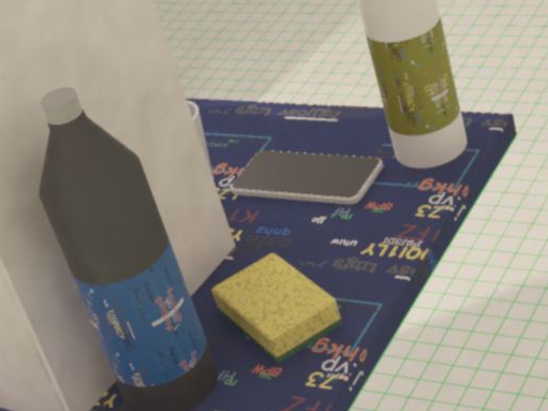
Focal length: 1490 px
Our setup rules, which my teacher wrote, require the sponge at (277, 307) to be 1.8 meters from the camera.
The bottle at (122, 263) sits 1.2 meters from the camera.
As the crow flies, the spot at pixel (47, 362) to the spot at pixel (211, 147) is 0.5 meters.
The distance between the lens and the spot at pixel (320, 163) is 1.6 meters.
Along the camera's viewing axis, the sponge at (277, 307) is 1.4 meters out.
